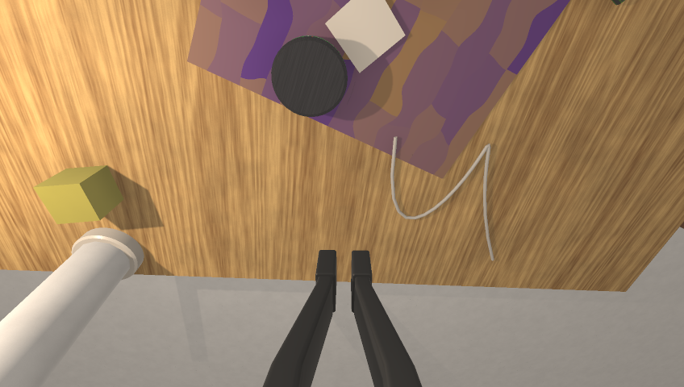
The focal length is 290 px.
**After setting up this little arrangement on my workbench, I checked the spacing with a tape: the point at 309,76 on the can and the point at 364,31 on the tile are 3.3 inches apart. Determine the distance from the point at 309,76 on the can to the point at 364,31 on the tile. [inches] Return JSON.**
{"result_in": 3.3}

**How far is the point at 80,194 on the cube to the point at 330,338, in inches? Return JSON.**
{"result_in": 63.9}

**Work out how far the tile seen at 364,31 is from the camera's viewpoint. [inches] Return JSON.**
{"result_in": 13.3}

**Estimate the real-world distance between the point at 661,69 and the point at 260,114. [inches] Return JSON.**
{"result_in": 21}

